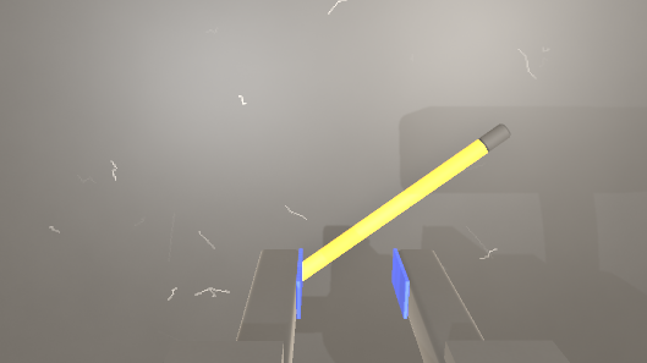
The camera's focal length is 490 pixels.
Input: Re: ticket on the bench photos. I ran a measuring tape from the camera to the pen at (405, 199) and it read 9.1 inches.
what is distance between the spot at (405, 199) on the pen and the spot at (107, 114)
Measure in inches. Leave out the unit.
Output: 5.7
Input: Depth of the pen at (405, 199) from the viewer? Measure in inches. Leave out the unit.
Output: 9.1
